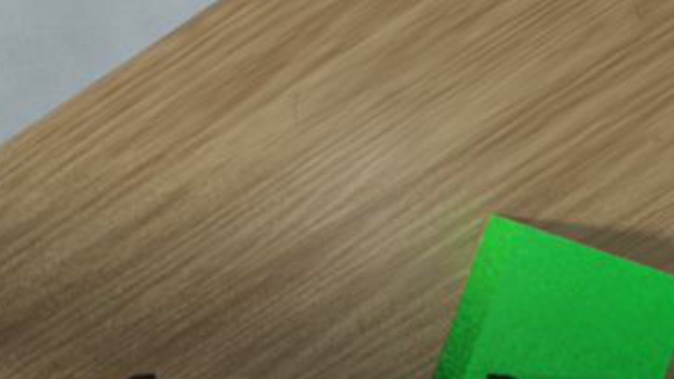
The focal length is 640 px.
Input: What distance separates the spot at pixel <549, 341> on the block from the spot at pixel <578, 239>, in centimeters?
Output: About 3.7 cm
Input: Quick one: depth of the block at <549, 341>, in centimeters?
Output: About 14.4 cm
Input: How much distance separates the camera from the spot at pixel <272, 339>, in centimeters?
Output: About 17.1 cm
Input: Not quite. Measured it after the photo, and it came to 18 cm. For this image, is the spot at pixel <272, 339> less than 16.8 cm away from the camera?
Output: Nope
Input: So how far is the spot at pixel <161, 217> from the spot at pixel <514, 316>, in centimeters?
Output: About 9.8 cm
